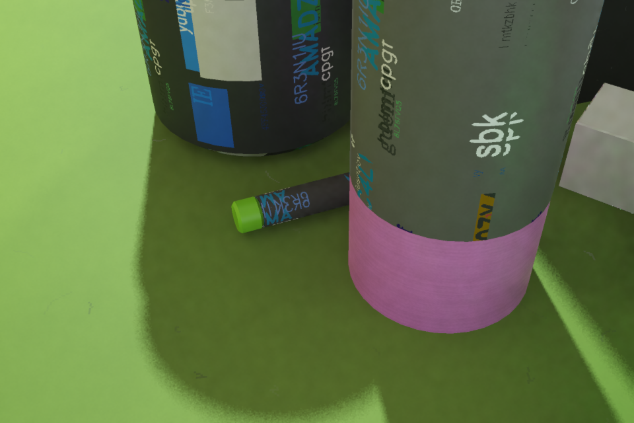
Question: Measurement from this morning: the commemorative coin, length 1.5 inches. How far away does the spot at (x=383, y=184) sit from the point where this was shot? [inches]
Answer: 7.8 inches, roughly.

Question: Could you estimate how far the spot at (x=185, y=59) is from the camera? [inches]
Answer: Approximately 10.3 inches.

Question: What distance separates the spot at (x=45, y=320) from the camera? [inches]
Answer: 9.2 inches.

